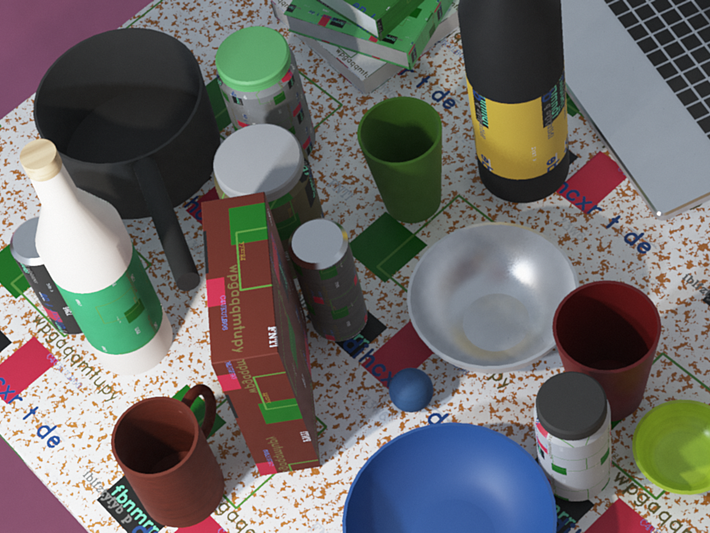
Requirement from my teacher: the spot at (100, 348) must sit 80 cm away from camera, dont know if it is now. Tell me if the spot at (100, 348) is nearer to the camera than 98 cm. No.
